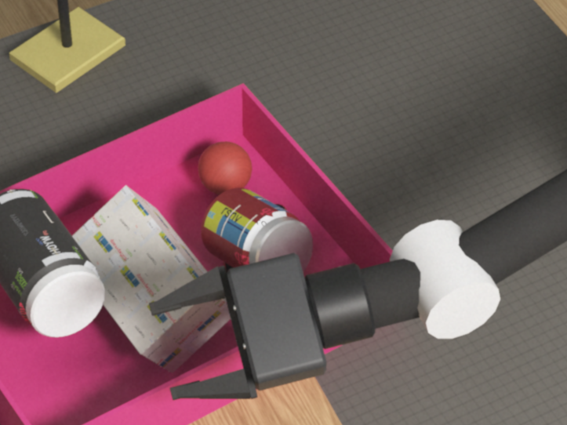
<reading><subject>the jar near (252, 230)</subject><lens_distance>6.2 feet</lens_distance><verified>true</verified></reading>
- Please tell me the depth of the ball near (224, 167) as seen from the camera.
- 6.6 feet
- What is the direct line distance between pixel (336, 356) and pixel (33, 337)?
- 1 foot
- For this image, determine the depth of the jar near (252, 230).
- 6.2 feet
